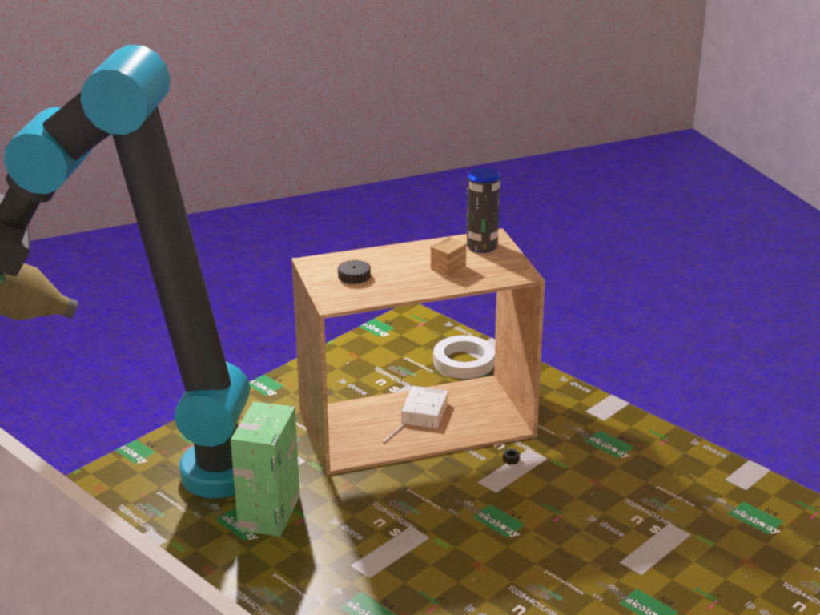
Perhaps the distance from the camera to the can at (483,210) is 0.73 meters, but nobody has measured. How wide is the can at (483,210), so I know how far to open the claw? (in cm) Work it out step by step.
Distance ~ 221.5 cm
Edges: (466, 209), (498, 210)
Span in the image = sqrt((498 - 466)**2 + (210 - 209)**2) = 32 px
Focal length ~ 1360 px
Physical span = distance * span in the image / focal length = 221.5 * 32 / 1360 = 5.2 cm
